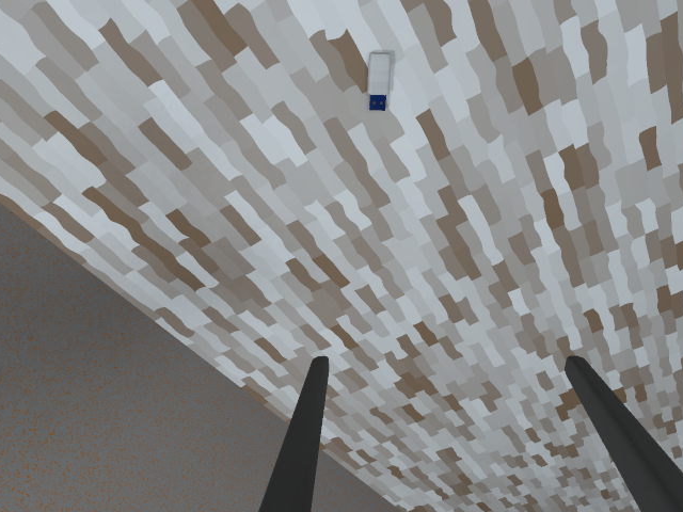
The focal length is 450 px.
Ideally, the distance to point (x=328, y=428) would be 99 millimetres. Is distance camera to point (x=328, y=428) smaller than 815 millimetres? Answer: yes
